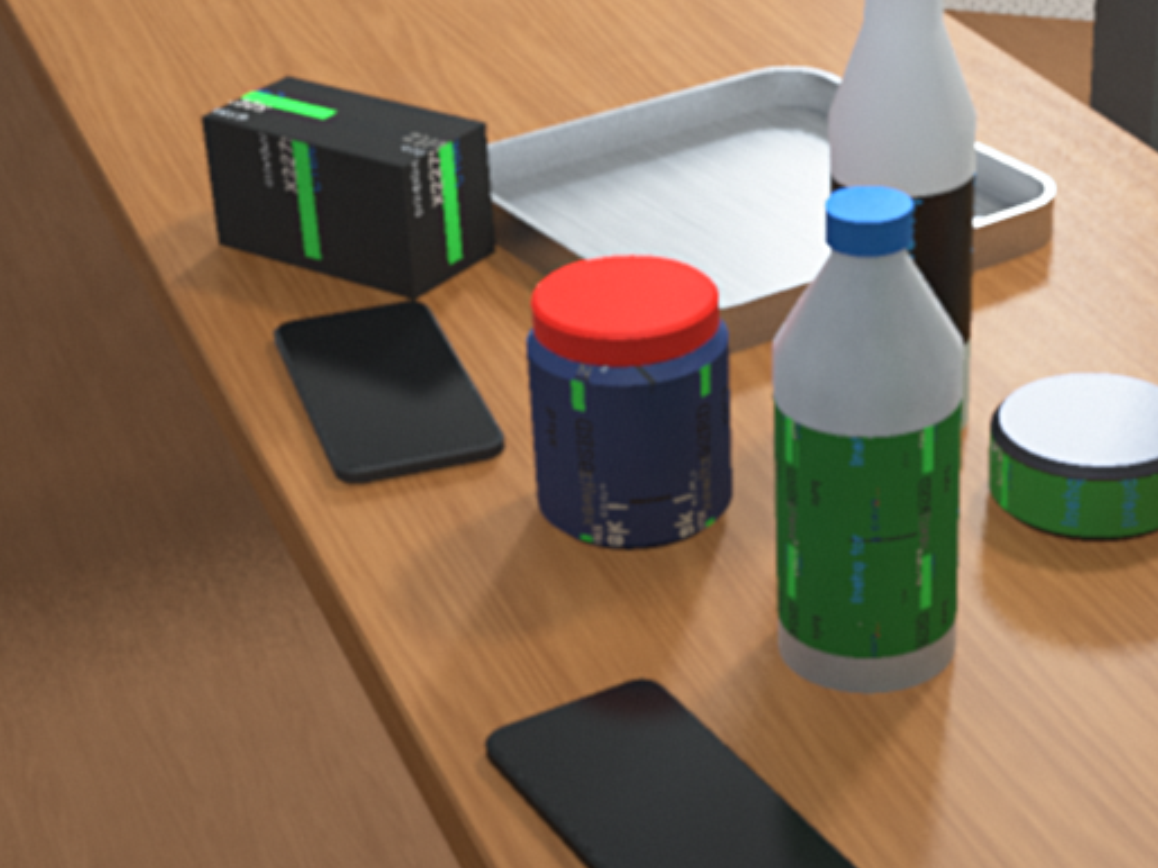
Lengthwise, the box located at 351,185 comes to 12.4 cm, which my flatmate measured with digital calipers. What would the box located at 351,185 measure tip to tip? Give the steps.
True span = 12.4 cm (as stated)
So the length is 12.4 cm.
